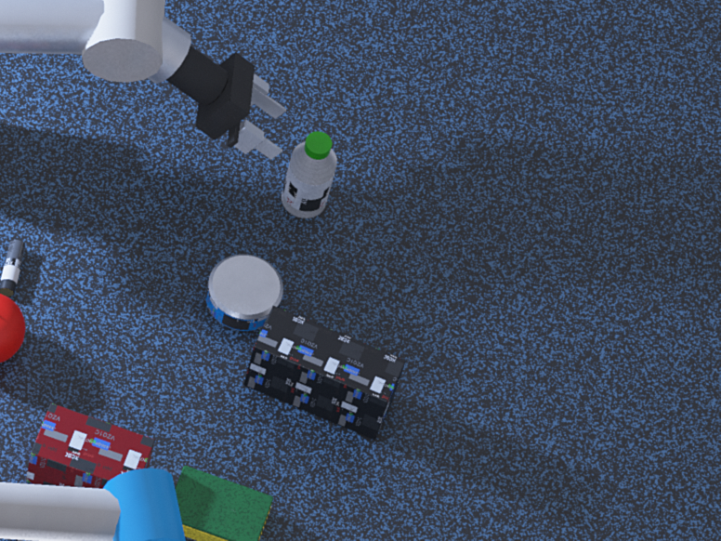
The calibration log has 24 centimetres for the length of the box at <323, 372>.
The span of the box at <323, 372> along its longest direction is 24 centimetres.
